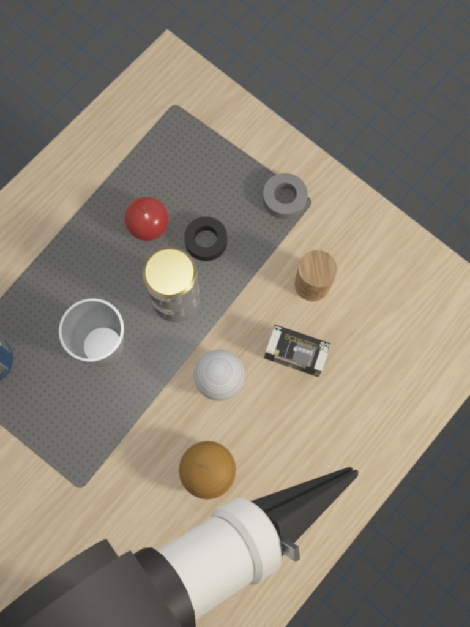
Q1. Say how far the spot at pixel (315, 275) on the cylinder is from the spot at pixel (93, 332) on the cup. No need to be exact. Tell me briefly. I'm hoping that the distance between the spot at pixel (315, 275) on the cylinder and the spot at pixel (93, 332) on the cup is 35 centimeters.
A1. It comes to 31 centimeters.

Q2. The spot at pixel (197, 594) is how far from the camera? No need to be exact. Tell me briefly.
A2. Around 61 centimeters.

